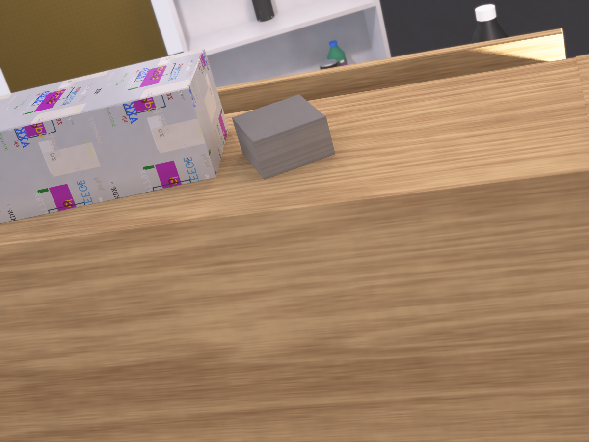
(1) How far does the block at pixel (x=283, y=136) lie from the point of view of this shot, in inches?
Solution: 23.4 inches
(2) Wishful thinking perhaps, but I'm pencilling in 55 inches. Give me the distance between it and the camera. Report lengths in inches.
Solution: 23.4 inches
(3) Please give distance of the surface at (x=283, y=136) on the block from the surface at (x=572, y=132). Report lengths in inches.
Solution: 7.1 inches
